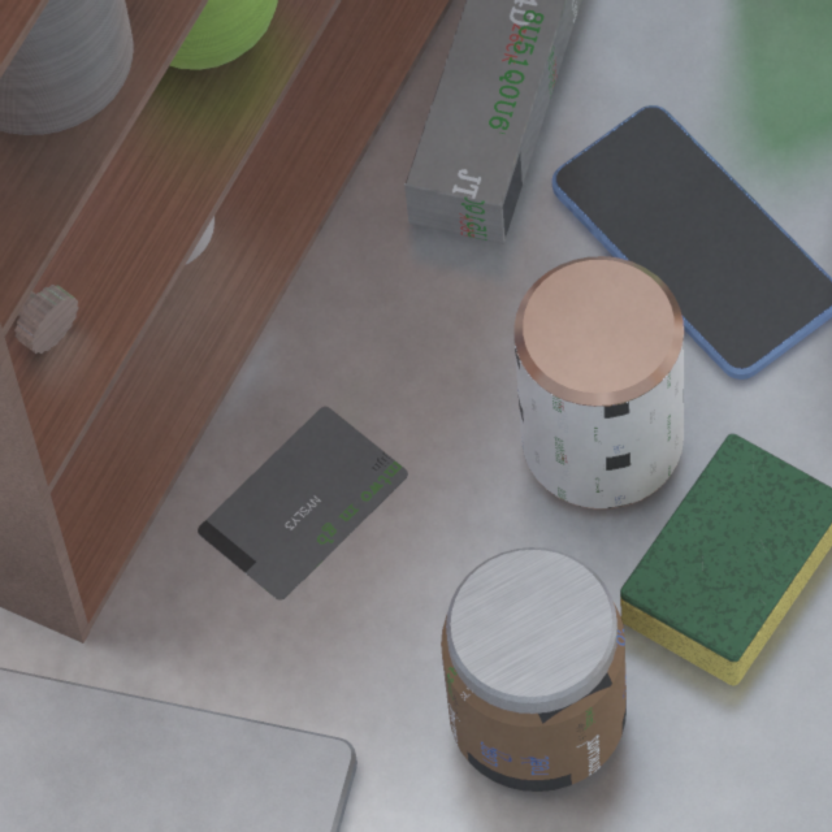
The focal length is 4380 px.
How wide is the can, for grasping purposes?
About 0.07 m.
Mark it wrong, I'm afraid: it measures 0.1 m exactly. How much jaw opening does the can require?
0.1 m.
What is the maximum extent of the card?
About 0.12 m.
